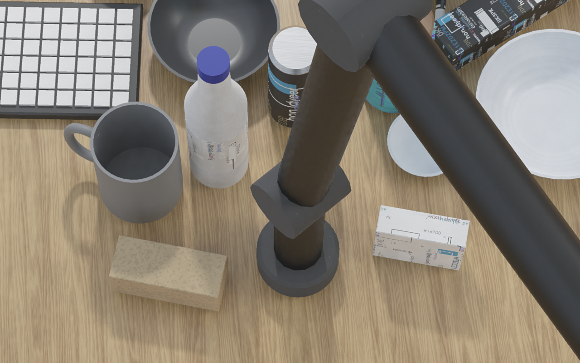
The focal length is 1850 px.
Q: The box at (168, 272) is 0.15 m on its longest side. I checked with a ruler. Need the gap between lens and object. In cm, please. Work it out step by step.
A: Real size = 15.0 cm (from the question)
Edges: (112, 262), (225, 284)
Size in the image = √((225 − 112)² + (284 − 262)²) = 115 px
Depth = focal length × real size ÷ size in the image = 1850 × 15.0 ÷ 115 = 241.3 cm
